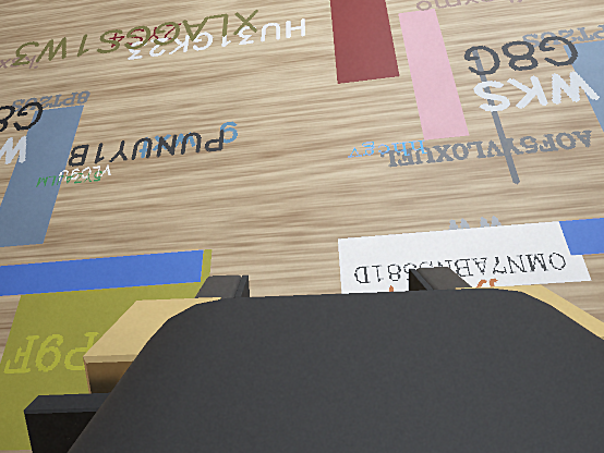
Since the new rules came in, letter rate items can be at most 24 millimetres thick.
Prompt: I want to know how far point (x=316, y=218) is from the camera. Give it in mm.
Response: 232

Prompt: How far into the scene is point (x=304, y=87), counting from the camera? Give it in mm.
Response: 282

